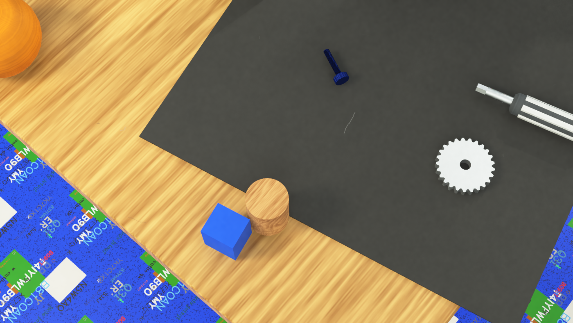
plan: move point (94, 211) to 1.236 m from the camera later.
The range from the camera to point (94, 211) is 1.378 m.
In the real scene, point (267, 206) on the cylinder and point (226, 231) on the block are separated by 0.041 m, point to point.
